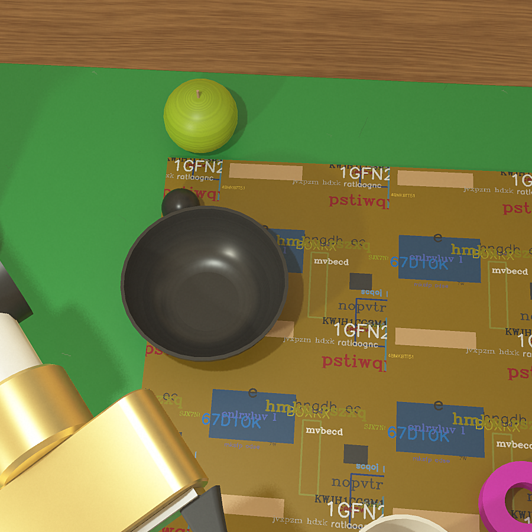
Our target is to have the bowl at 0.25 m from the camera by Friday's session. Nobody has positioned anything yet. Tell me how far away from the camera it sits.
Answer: Roughly 0.924 m from the viewpoint.
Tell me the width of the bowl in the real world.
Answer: Around 0.139 m, I'd say.
